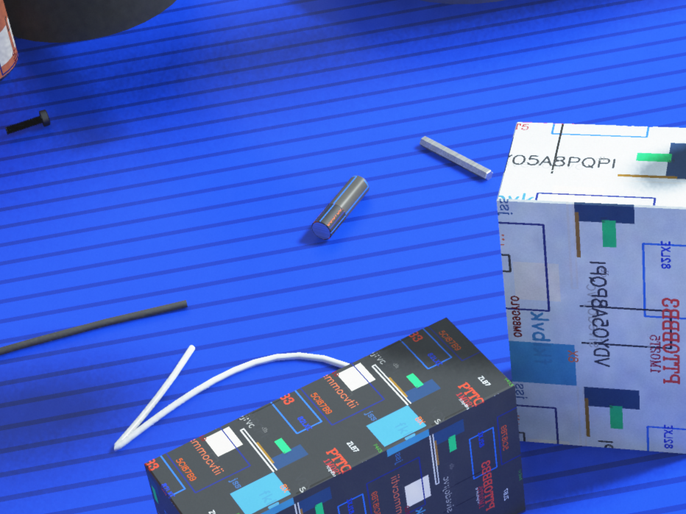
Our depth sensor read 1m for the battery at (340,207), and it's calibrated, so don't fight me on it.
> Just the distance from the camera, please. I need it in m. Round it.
1
